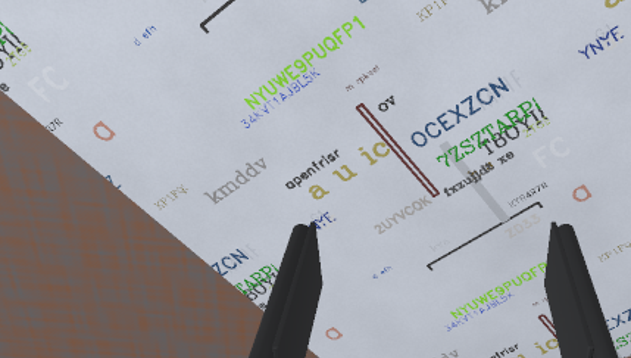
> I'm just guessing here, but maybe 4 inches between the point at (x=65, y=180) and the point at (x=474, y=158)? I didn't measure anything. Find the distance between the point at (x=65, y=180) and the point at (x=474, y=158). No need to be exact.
about 5 inches
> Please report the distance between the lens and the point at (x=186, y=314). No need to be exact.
about 9 inches
